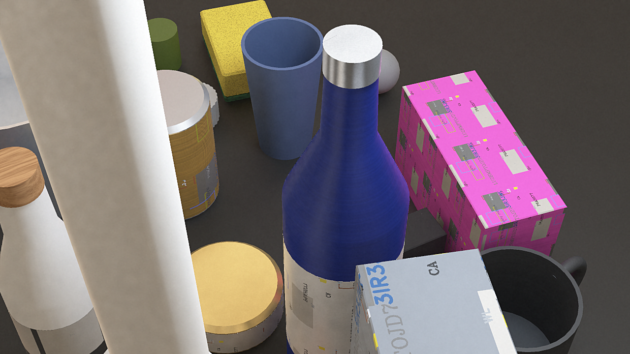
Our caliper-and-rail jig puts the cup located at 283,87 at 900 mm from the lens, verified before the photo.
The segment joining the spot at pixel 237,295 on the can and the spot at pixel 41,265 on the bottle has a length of 220 mm.
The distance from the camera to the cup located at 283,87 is 900 mm.
